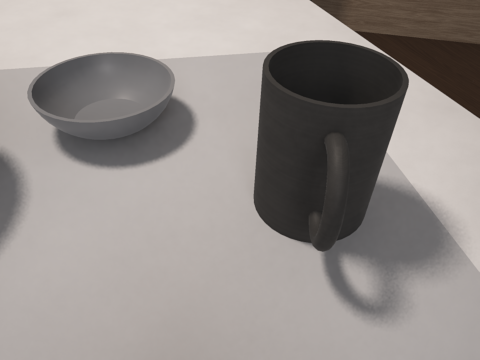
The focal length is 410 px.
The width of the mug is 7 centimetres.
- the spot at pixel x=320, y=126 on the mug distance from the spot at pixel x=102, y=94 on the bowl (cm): 23
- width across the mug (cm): 7
